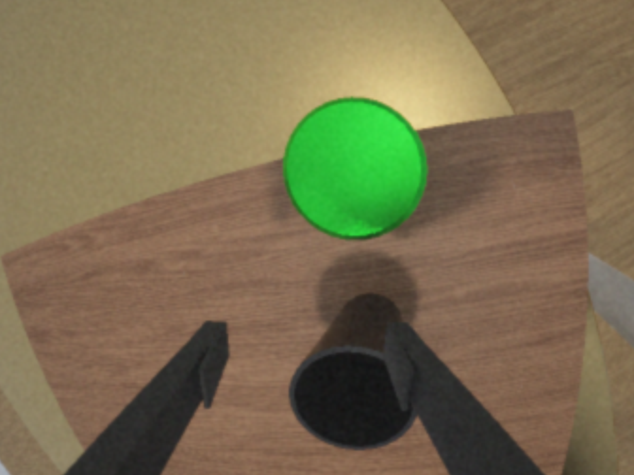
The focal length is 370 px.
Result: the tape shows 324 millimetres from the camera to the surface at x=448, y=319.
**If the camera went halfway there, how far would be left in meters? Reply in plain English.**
That would be 0.162 metres.

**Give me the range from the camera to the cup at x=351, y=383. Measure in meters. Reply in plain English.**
Depth: 0.294 metres.

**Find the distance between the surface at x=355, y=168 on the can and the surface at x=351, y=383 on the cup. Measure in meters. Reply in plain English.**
0.176 metres

